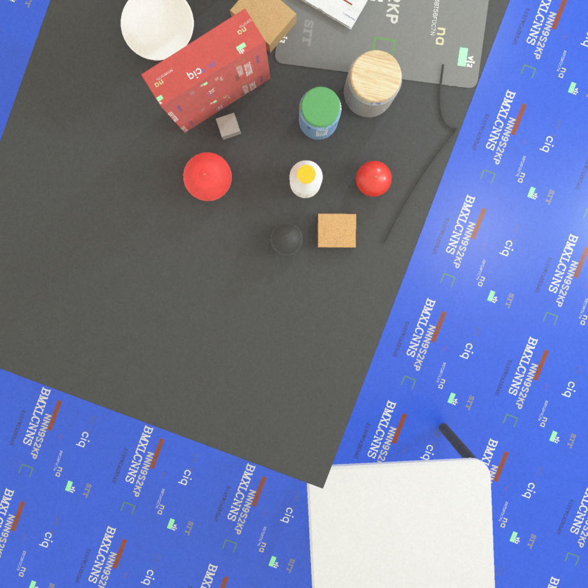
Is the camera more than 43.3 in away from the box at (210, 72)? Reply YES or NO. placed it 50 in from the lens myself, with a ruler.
YES.
